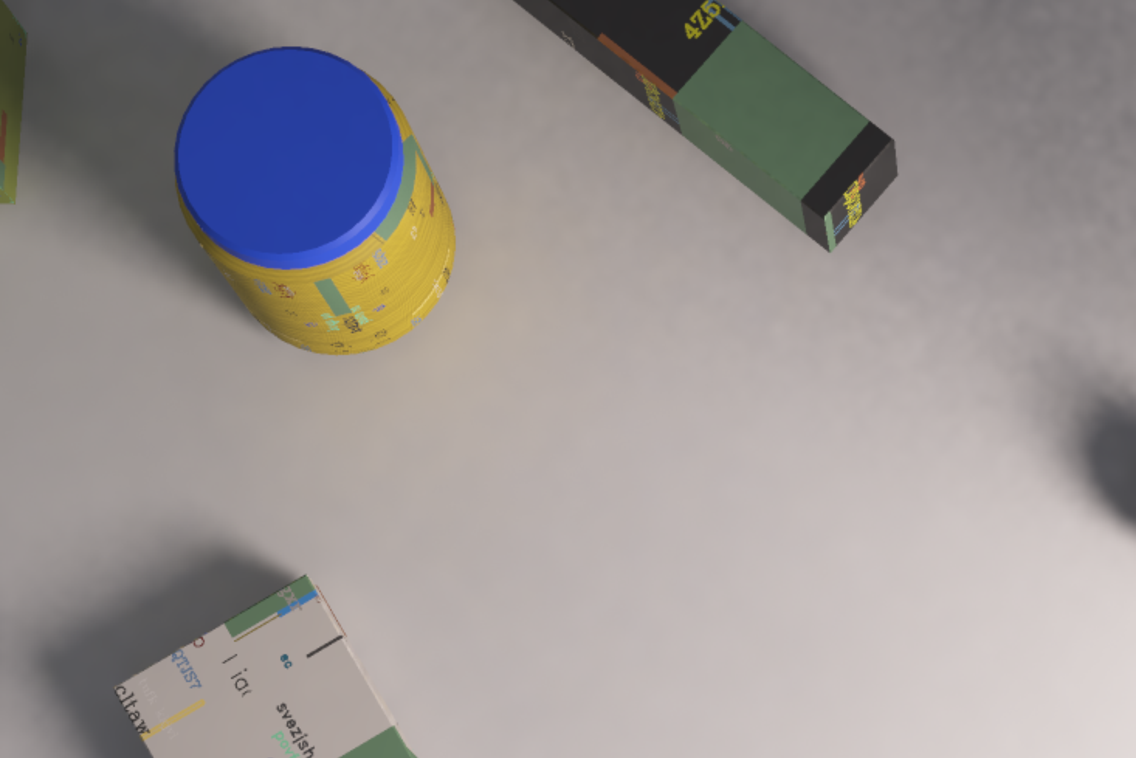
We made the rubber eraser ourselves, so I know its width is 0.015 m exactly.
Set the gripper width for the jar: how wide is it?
0.08 m.
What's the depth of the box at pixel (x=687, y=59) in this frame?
1.44 m.
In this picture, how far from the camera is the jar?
1.34 m.
